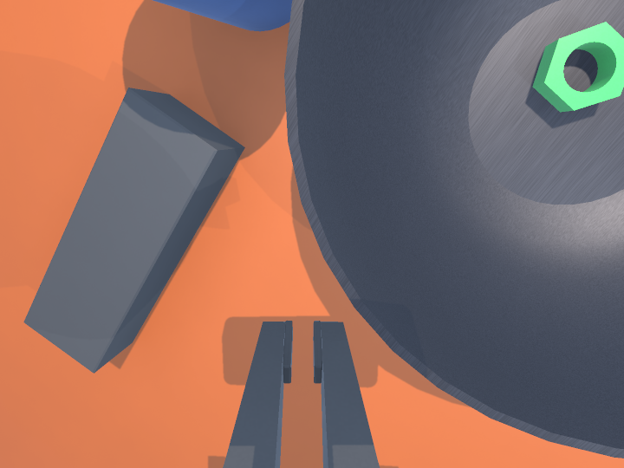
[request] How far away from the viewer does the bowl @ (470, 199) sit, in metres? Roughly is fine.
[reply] 0.17 m
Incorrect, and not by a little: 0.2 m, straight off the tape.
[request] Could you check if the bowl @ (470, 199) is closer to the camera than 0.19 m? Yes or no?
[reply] no
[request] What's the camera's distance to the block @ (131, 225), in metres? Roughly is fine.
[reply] 0.21 m
